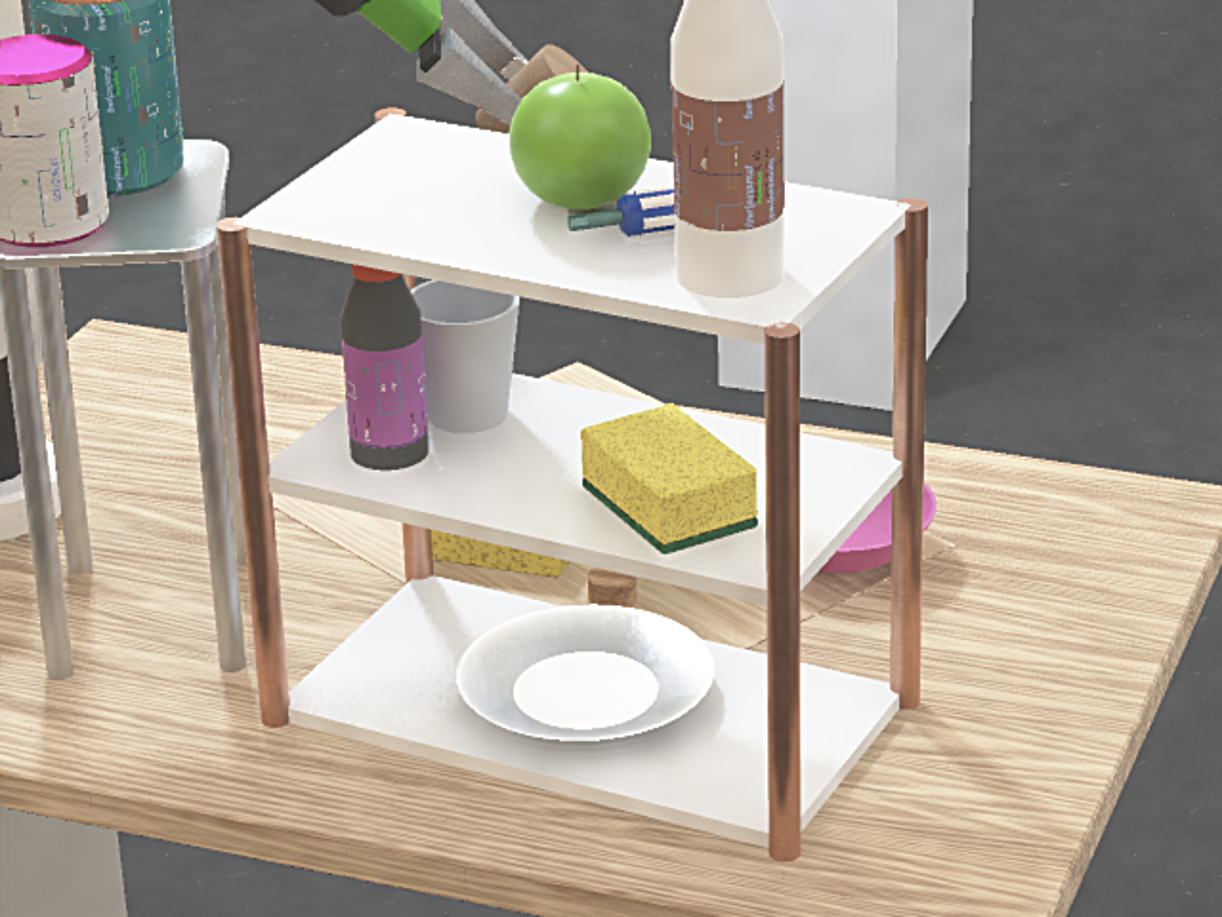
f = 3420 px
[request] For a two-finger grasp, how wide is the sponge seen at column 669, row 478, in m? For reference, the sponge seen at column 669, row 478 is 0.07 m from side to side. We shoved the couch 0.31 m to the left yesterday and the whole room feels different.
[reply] 0.07 m
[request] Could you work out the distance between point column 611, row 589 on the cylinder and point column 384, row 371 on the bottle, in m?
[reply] about 0.27 m
